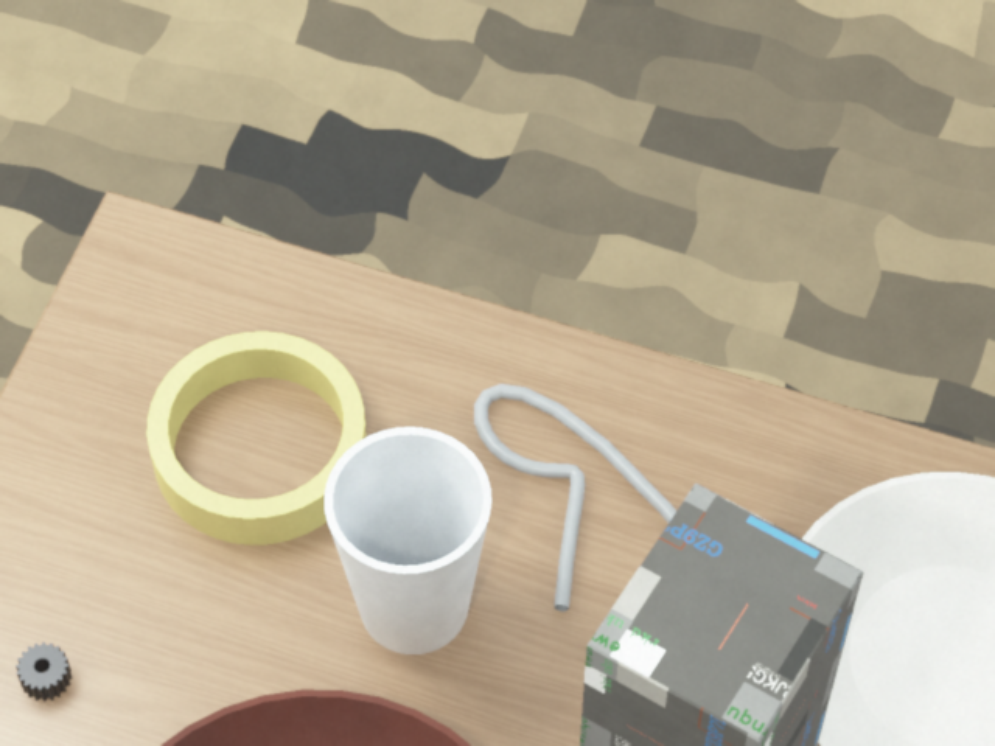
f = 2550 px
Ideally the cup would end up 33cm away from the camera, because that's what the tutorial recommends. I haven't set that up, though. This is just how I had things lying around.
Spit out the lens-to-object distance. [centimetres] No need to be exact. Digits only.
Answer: 107
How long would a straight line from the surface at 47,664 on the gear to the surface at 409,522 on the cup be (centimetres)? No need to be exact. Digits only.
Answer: 16
